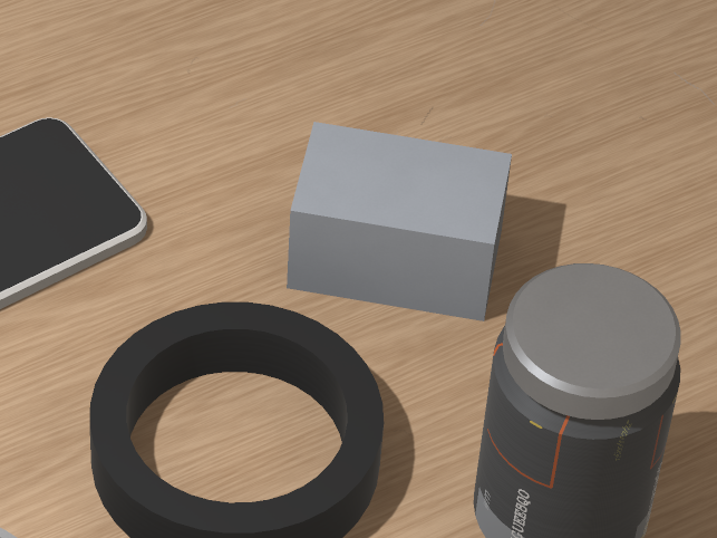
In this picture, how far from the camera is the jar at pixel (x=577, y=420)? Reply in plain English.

Depth: 85.4 cm.

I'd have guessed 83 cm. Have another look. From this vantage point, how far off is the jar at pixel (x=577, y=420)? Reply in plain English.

Looks like 85.4 cm.

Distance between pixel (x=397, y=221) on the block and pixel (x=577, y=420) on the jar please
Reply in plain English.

Around 14.1 cm, point to point.

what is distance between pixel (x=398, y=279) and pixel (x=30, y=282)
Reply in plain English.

approx 13.4 cm

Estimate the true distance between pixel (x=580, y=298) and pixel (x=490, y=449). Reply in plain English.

approx 6.3 cm

